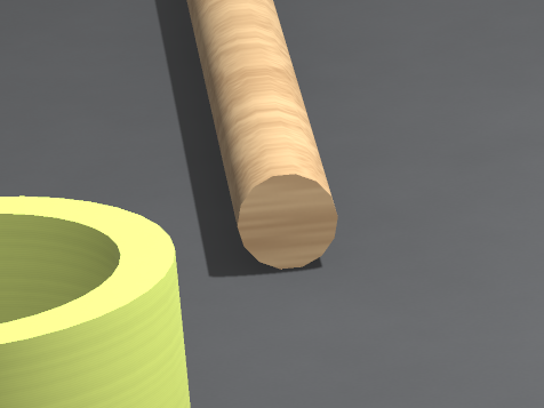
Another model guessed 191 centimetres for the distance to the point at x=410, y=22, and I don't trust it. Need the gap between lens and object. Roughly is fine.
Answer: around 120 centimetres
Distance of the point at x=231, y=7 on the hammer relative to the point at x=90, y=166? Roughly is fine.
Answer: around 7 centimetres
